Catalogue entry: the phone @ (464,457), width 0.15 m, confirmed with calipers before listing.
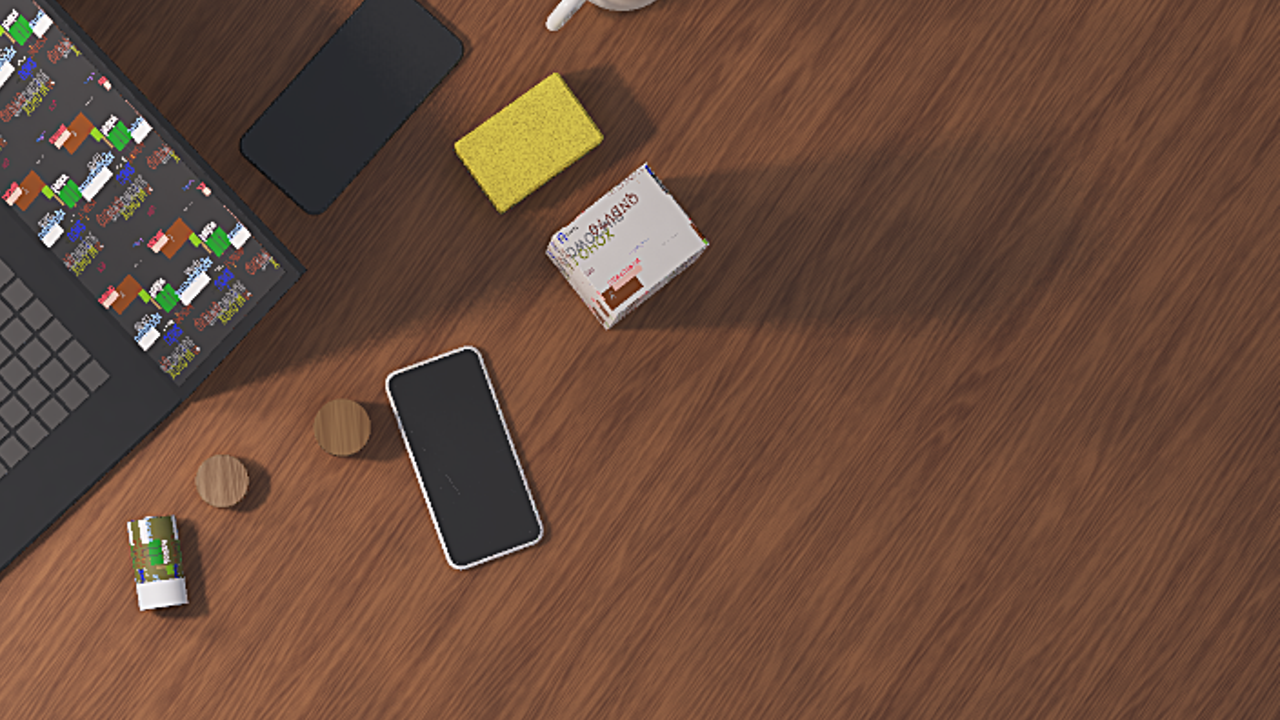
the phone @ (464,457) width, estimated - 0.15 m.
